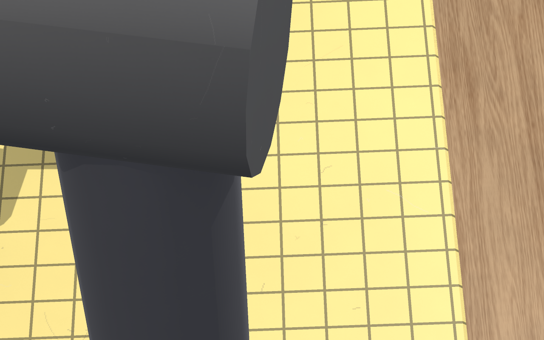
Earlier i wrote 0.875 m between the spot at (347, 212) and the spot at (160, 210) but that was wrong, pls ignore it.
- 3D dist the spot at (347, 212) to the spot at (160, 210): 0.372 m
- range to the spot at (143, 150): 0.483 m
